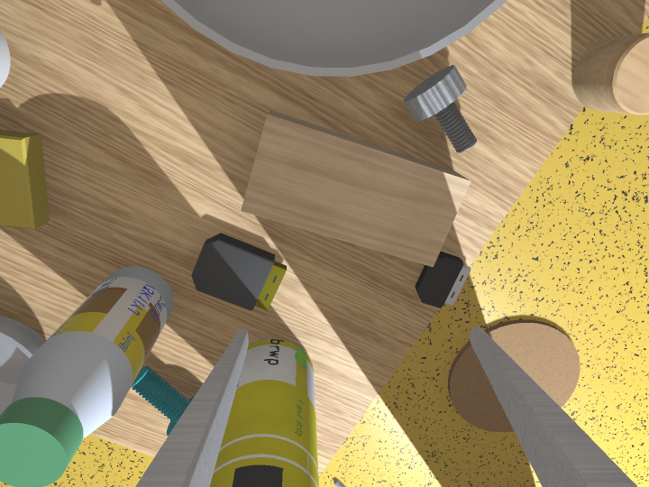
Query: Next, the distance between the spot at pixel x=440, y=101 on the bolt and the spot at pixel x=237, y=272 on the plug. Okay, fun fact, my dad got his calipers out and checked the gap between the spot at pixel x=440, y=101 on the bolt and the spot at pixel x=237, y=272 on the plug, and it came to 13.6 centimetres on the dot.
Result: 13.6 centimetres
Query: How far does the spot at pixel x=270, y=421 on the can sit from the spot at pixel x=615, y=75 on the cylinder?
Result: 22 centimetres
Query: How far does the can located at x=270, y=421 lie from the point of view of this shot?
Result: 20.6 centimetres
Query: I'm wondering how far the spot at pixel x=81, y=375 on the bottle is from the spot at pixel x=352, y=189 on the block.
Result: 14 centimetres
